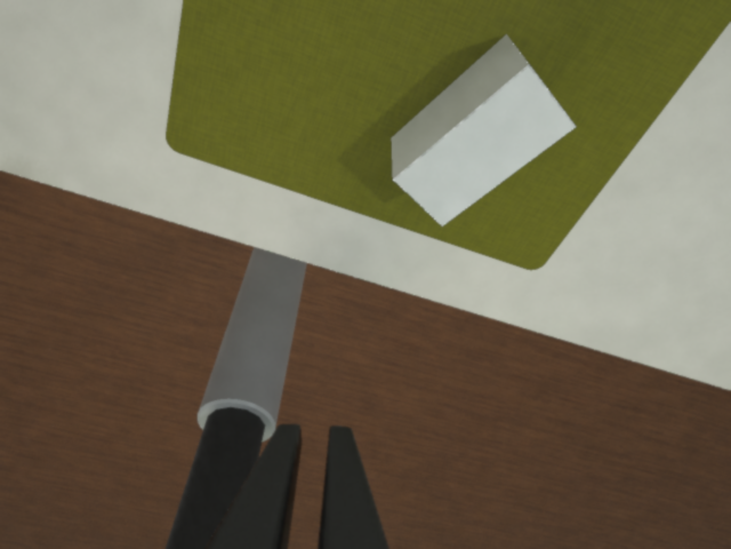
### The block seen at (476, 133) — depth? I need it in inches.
12.1 inches

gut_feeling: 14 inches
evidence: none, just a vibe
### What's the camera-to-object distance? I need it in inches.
12.1 inches

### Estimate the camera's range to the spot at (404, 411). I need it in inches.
70.4 inches

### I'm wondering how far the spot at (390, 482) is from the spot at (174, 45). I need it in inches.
80.1 inches

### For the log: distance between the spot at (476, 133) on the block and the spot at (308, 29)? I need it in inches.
5.2 inches

